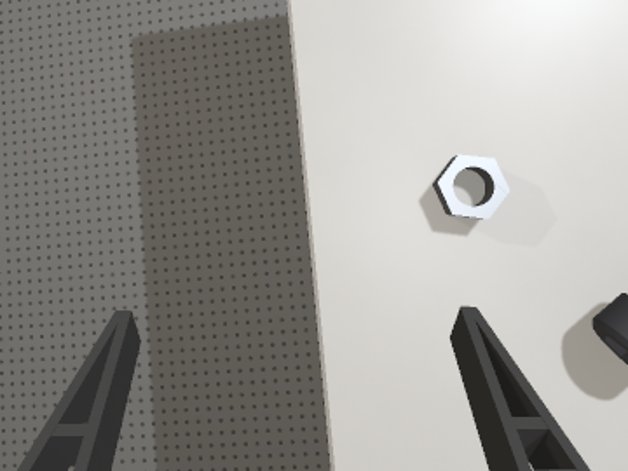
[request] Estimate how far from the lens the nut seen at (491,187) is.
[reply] 8.6 inches
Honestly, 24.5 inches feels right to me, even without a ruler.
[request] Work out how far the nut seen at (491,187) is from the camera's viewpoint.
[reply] 8.6 inches
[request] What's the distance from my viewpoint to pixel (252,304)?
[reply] 34.8 inches
